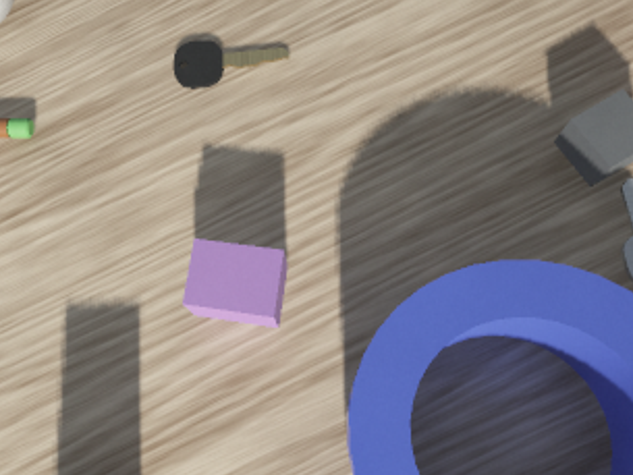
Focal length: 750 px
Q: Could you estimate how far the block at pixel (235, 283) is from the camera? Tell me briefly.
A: The camera is 286 mm from the block at pixel (235, 283).
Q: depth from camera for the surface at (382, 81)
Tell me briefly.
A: 338 mm.
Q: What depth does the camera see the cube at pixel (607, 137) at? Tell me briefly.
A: I'd estimate 304 mm.
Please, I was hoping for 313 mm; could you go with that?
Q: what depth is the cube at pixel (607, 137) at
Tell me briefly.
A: That's 304 mm.
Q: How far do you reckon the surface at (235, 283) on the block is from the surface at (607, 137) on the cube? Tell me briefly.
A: My estimate is 151 mm.
